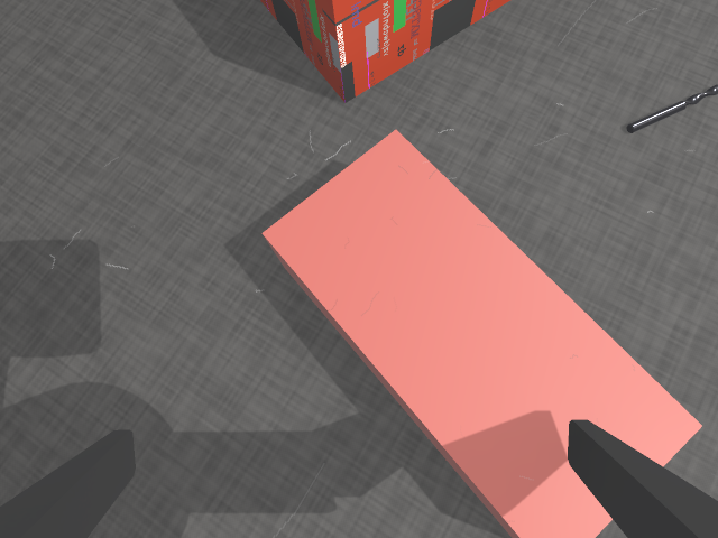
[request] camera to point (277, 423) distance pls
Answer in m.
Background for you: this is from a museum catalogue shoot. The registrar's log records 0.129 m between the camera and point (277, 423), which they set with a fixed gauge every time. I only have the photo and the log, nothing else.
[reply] 0.129 m
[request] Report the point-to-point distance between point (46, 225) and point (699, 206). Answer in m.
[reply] 0.196 m
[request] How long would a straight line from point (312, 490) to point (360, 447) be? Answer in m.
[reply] 0.016 m
